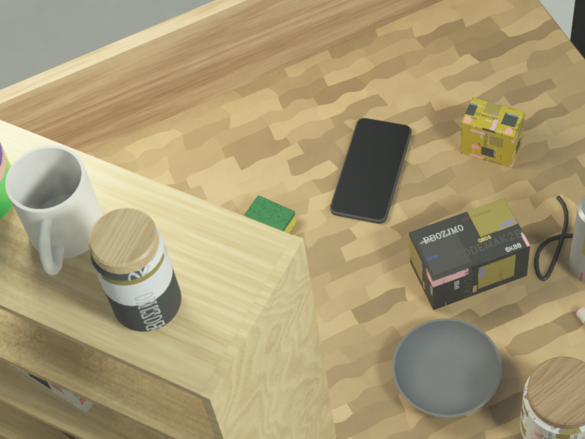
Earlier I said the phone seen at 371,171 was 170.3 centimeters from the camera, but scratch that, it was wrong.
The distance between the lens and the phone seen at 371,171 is 173.2 centimeters.
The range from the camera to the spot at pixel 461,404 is 155 centimeters.
